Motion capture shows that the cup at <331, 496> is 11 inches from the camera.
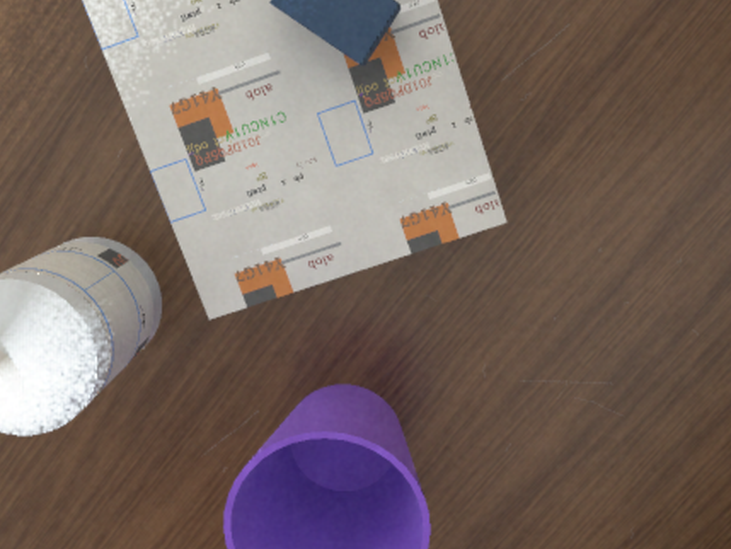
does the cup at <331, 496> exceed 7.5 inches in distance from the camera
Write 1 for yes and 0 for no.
1
